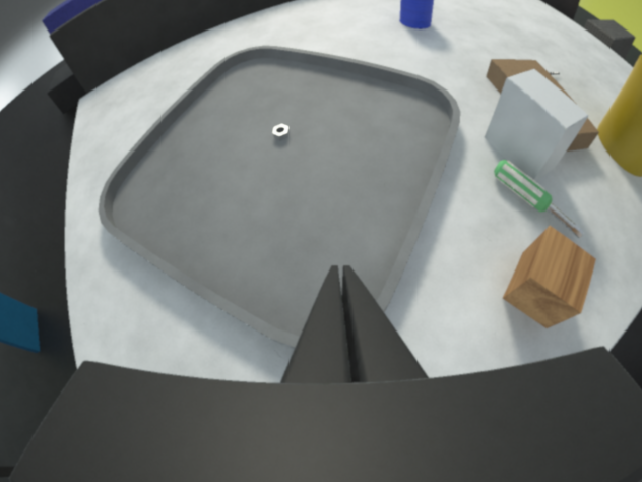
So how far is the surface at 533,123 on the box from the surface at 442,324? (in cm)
About 17 cm.
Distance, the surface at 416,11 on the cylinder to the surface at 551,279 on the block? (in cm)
About 37 cm.
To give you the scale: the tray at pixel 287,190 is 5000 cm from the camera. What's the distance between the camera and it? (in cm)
I think there's been a mix-up: it looks like 25 cm, not 5000 cm.
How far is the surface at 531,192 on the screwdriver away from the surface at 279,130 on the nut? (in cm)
About 22 cm.
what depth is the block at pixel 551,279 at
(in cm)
About 16 cm.
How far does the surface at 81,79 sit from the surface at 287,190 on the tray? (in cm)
About 51 cm.
